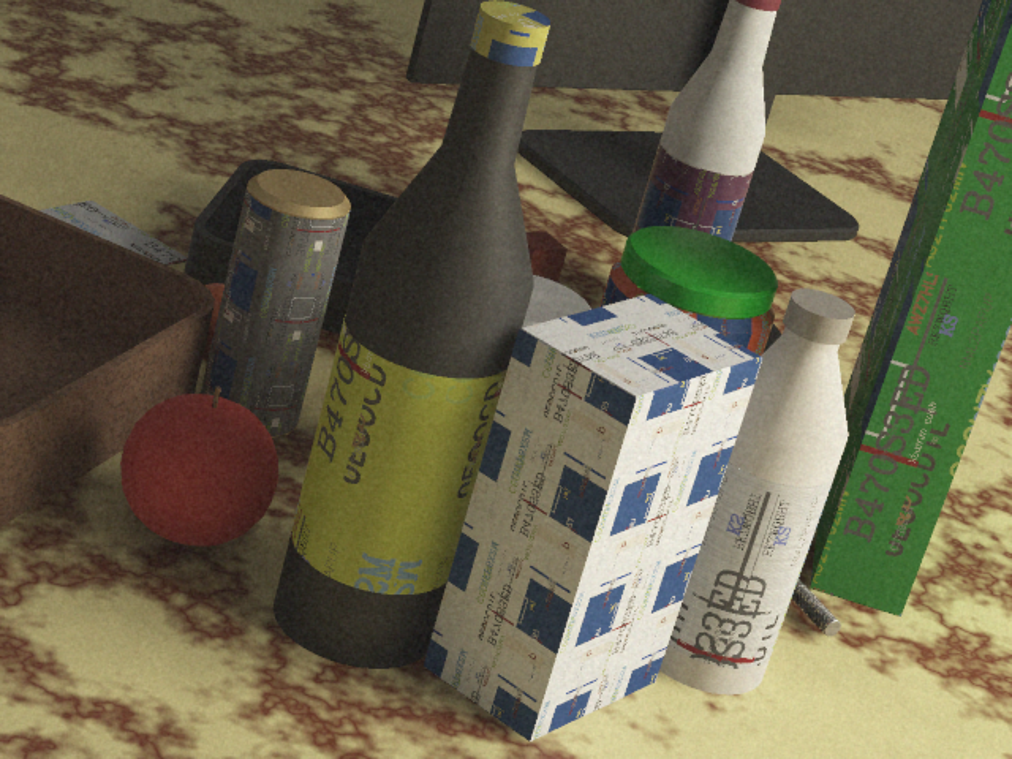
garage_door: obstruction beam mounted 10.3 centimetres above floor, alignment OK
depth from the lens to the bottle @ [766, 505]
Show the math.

Physical size ≈ 19.8 cm
Edge pixels: (708, 691), (836, 297)
Size in pixels = √((836 - 708)² + (691 - 297)²) = 414 px
Focal length ≈ 2460 px
Distance = focal length × physical size / size in pixels = 2460 × 19.8 / 414 = 117.7 cm
